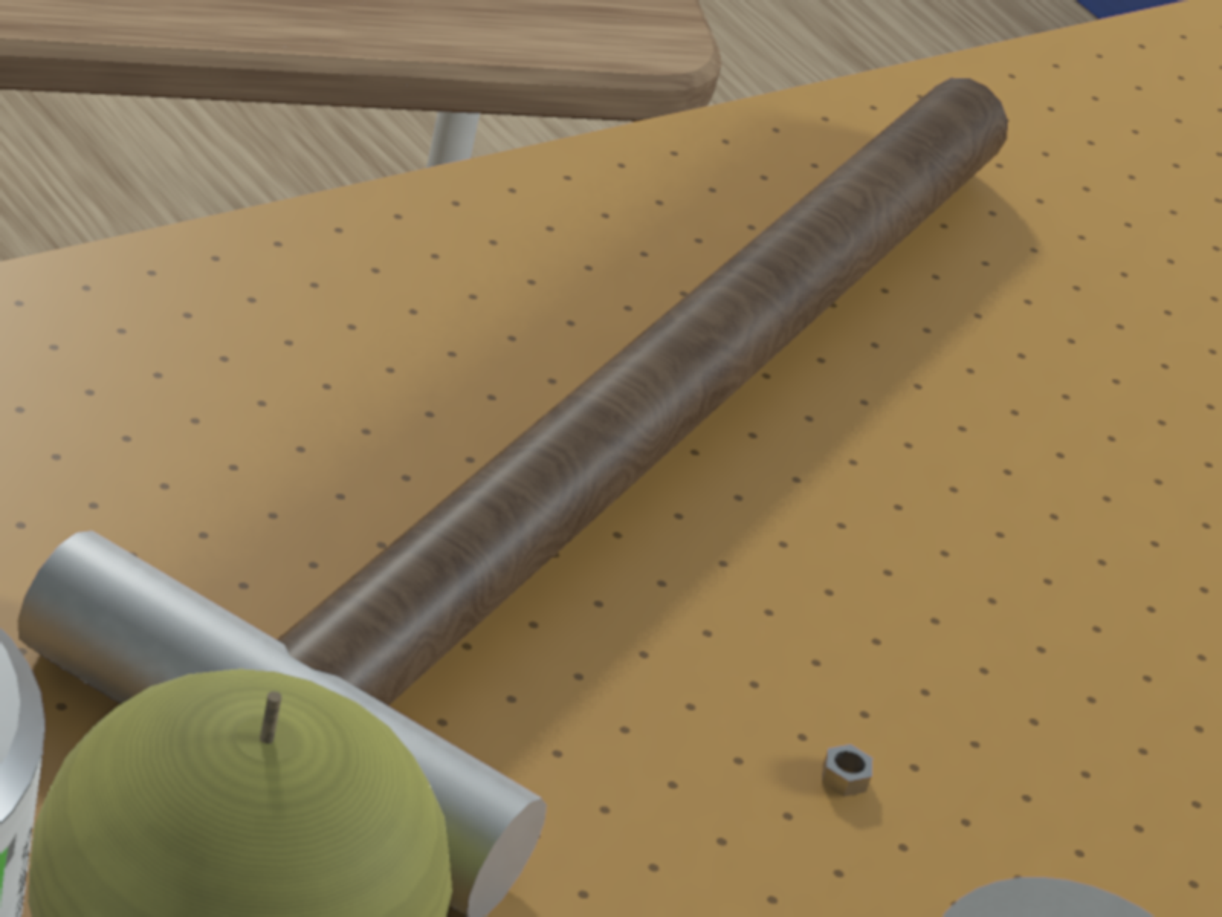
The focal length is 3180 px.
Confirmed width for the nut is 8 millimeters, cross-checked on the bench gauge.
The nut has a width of 8 millimeters.
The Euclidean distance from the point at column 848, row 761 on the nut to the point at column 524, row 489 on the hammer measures 69 millimeters.
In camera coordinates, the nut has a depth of 517 millimeters.
